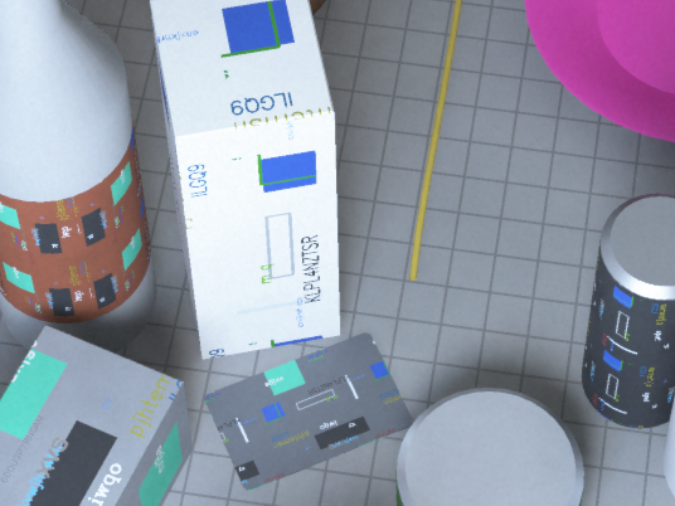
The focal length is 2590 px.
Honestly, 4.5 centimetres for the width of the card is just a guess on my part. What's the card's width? Something like 5.2 centimetres.
